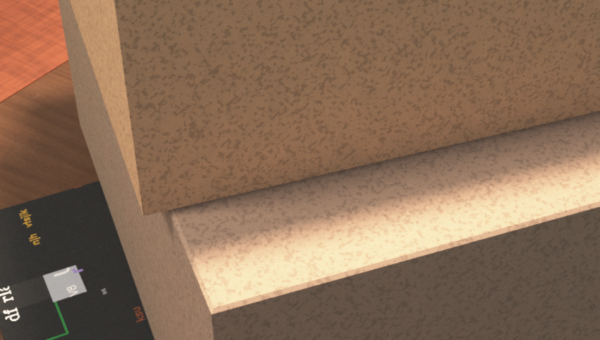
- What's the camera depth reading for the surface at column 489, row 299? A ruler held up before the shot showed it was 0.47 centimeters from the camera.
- 0.47 centimeters can't be right. It looks like about 23.6 centimeters.
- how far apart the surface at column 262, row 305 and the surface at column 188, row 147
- Somewhere around 3.6 centimeters.
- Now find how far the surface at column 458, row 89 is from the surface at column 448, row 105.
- Around 0.5 centimeters.
